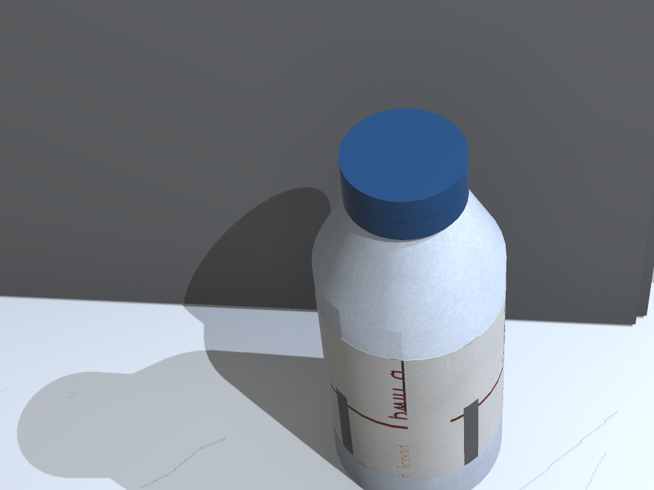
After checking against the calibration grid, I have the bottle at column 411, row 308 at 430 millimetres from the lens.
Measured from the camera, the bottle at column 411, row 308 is 430 millimetres away.
